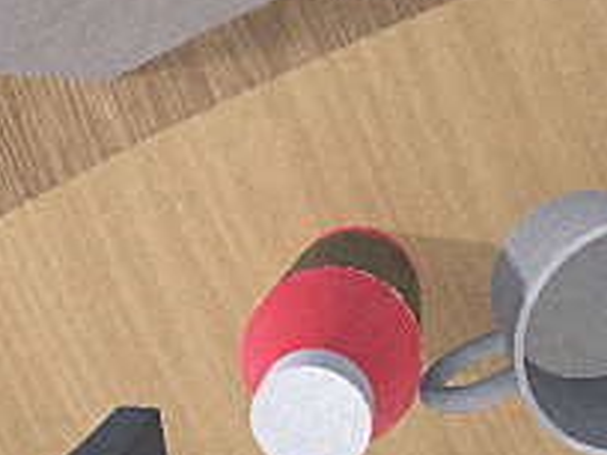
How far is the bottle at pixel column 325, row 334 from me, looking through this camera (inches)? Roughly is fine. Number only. 7
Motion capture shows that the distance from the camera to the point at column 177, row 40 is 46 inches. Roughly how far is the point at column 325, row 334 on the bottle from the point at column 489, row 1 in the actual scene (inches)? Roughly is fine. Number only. 7
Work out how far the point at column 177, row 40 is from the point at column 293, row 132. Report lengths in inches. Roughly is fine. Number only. 37
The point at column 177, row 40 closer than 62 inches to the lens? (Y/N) Y
